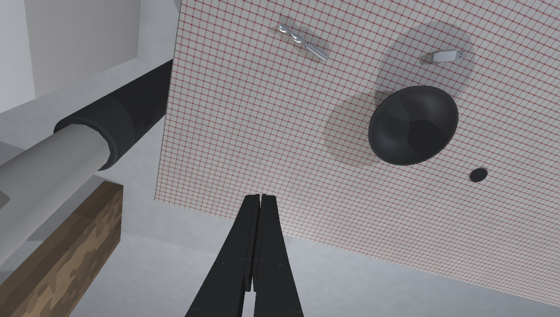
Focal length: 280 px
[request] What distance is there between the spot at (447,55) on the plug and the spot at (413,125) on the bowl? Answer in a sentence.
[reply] The straight-line distance between the spot at (447,55) on the plug and the spot at (413,125) on the bowl is 9.6 centimetres.
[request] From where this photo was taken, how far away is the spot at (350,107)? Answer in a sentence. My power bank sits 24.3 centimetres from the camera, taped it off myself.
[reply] The distance from the camera to the spot at (350,107) is 38.5 centimetres.
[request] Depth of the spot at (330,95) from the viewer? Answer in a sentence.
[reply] The distance between the lens and the spot at (330,95) is 37.6 centimetres.
